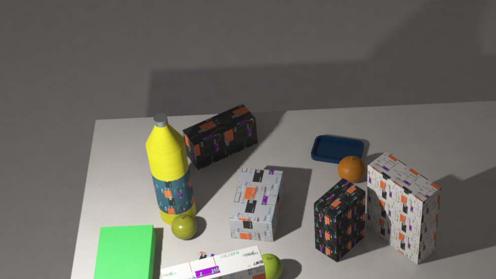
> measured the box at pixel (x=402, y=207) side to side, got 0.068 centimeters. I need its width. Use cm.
I think there's been a mix-up: it looks like 19 centimeters, not 0.068 centimeters.
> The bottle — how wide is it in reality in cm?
9 centimeters
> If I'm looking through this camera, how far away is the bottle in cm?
226 centimeters
